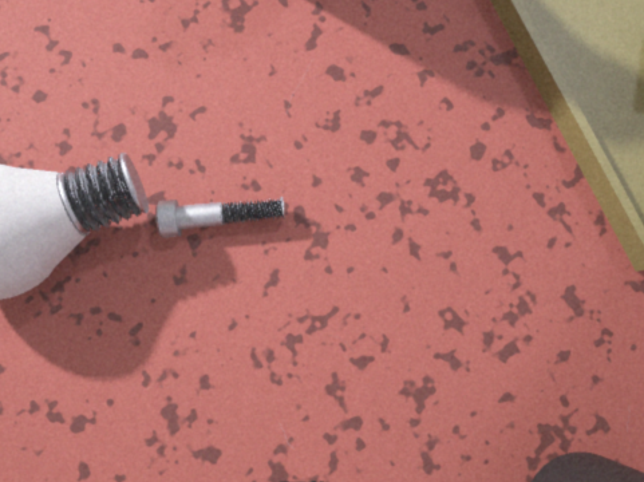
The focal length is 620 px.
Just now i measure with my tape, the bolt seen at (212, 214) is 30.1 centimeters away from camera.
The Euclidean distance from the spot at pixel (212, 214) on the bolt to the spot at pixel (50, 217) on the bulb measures 7.2 centimeters.
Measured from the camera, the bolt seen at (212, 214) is 30.1 centimeters away.
